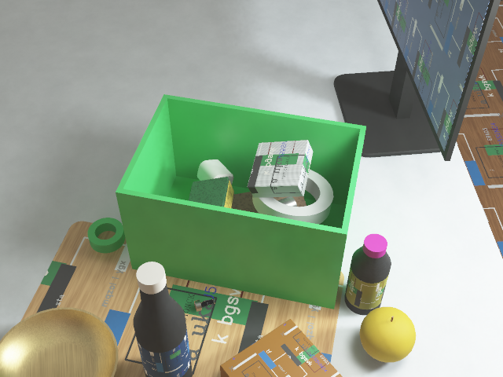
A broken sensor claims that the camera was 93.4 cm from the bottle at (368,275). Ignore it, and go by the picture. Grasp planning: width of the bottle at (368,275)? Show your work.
Depth ~ 89.5 cm
Edge pixels: (349, 269), (387, 278)
Apparent size = sqrt((387 - 349)**2 + (278 - 269)**2) = 39 px
Focal length ~ 680 px
True size = depth * apparent size / focal length = 89.5 * 39 / 680 = 5.1 cm
